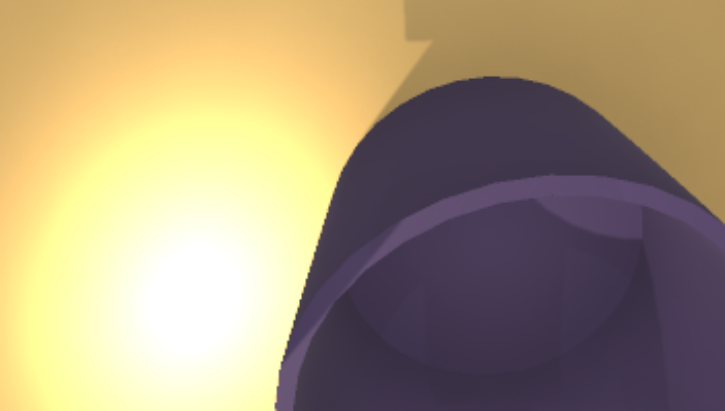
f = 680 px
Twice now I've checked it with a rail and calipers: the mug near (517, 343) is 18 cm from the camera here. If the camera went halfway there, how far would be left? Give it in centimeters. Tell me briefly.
That comes to 9 centimetres.
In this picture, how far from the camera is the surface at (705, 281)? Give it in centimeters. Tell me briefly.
That's 12.4 centimetres.
